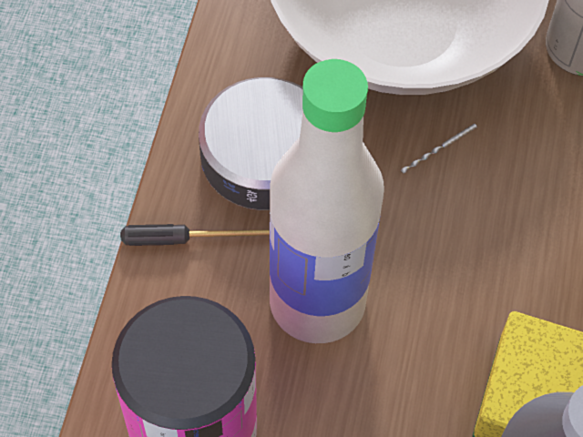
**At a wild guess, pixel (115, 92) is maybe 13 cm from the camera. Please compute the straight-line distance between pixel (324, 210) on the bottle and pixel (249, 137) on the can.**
About 17.4 cm.

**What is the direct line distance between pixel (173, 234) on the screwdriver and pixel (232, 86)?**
About 10.5 cm.

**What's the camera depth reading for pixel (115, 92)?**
About 200.4 cm.

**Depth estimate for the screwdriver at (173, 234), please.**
About 80 cm.

